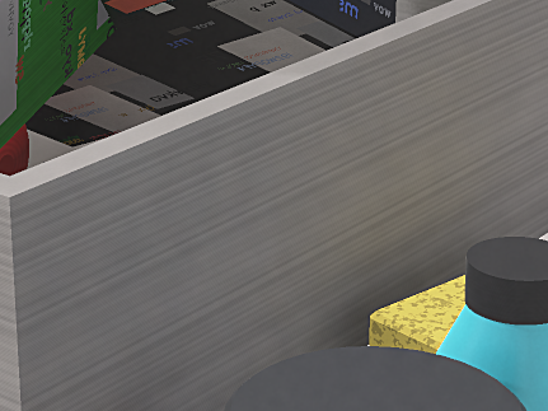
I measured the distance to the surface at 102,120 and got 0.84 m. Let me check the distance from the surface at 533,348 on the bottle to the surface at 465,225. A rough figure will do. Approx. 0.25 m
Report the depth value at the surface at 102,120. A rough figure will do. 0.84 m
